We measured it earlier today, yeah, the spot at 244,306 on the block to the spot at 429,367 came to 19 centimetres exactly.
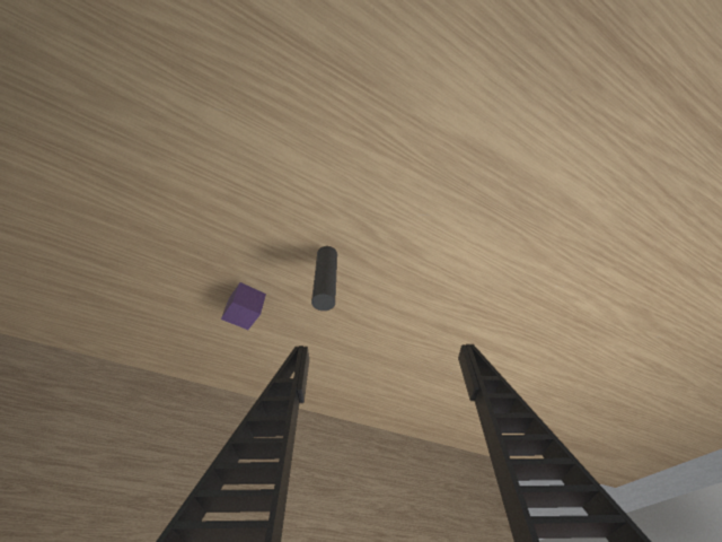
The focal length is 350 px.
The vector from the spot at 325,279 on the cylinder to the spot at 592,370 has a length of 31 centimetres.
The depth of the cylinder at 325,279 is 22 centimetres.
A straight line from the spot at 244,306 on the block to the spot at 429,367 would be 19 centimetres long.
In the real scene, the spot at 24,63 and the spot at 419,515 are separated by 76 centimetres, point to point.
